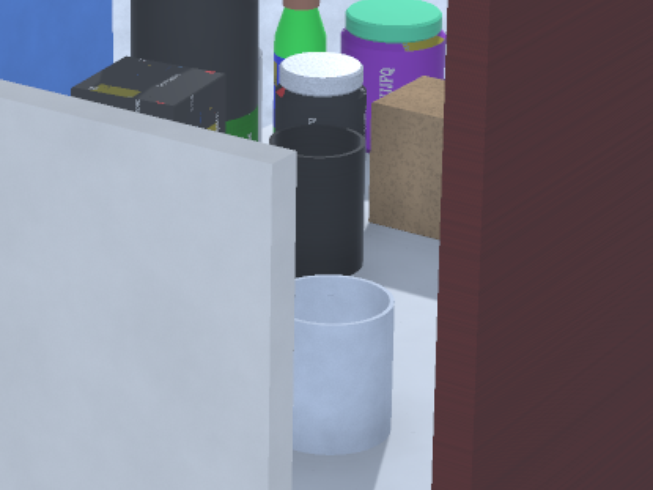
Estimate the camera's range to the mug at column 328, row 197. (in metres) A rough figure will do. Roughly 2.2m from the viewpoint.
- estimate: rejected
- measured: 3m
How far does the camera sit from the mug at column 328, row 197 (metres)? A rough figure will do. The camera is 3m from the mug at column 328, row 197.
